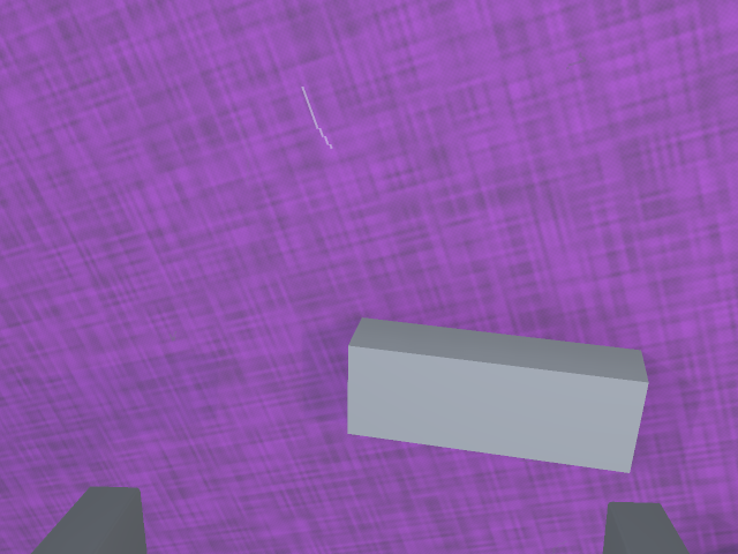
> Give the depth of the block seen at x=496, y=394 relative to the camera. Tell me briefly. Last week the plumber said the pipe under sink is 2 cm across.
The depth is 24 cm.
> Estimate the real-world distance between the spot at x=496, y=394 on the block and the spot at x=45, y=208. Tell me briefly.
Looks like 18 cm.
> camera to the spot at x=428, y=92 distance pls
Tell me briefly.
That's 23 cm.
